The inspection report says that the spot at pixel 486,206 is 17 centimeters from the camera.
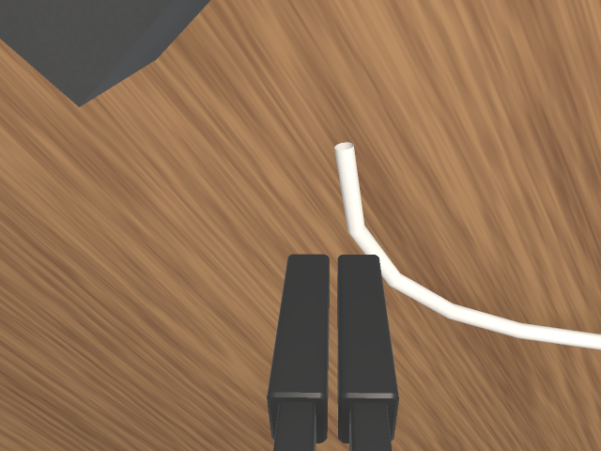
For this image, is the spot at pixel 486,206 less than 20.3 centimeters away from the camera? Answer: yep
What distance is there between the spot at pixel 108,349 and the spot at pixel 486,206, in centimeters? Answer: Between the spot at pixel 108,349 and the spot at pixel 486,206, the distance is 19.6 centimeters.
